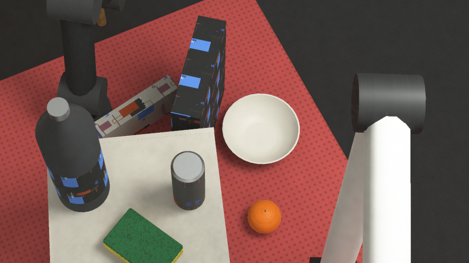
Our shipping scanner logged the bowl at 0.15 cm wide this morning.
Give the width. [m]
Roughly 0.15 metres. The 0.15 cm figure must have the wrong number or unit.
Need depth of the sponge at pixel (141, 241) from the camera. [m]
Around 1.55 metres
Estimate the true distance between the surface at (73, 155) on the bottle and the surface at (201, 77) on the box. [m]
Around 0.4 metres
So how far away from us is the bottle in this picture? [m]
Around 1.4 metres
